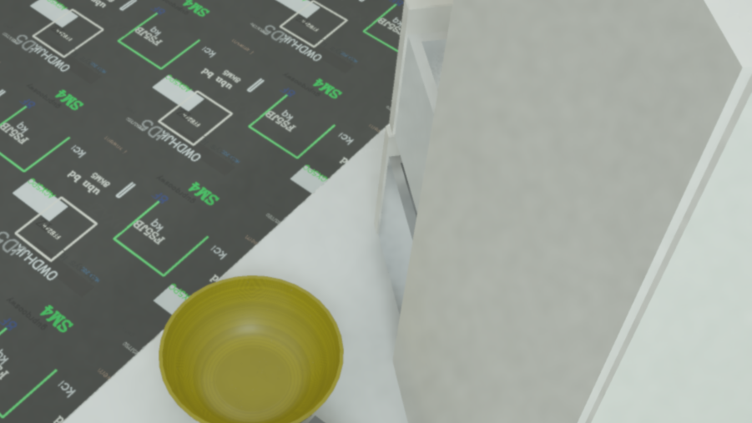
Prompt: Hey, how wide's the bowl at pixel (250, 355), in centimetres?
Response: 13.8 cm

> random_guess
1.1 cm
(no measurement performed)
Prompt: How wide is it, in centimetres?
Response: 13.8 cm

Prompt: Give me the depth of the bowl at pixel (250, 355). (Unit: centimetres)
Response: 91.4 cm

